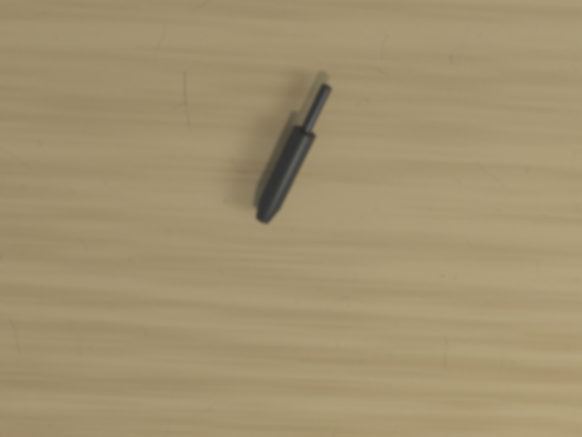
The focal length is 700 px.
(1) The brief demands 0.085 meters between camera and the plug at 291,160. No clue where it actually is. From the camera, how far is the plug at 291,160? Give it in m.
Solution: 0.238
